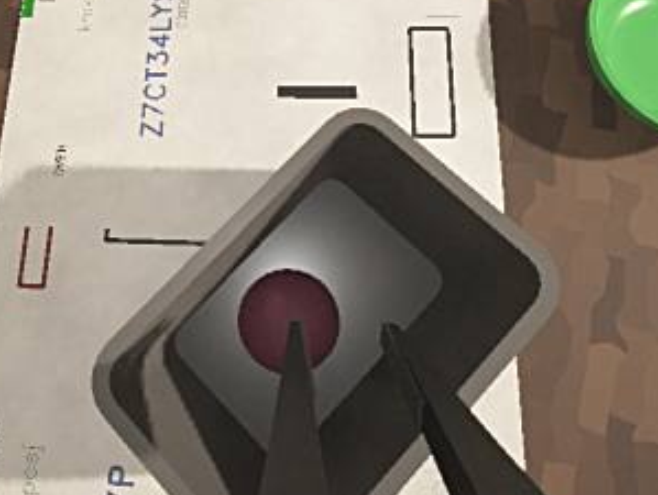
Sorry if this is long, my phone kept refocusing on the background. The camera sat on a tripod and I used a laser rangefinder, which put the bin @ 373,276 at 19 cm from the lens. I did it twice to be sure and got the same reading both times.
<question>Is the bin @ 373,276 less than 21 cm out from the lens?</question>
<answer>yes</answer>
